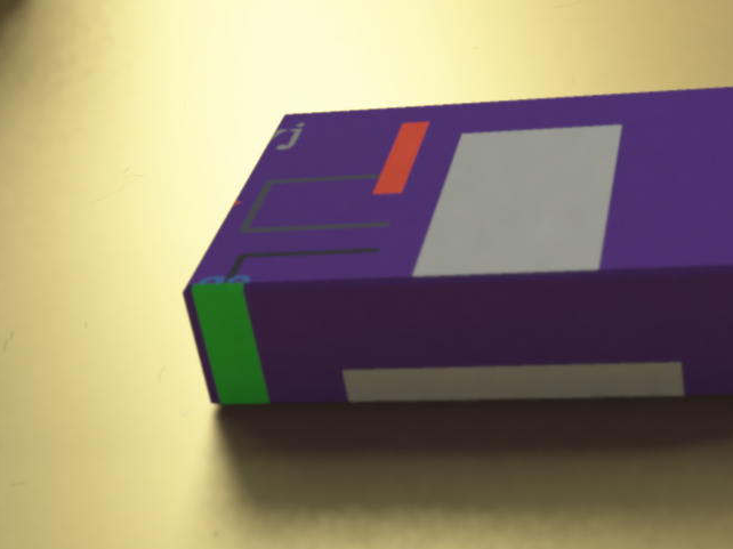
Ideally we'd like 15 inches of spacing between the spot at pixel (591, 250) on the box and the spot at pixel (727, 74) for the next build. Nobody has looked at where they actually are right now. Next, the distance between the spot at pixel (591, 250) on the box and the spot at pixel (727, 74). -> I get 4.1 inches.
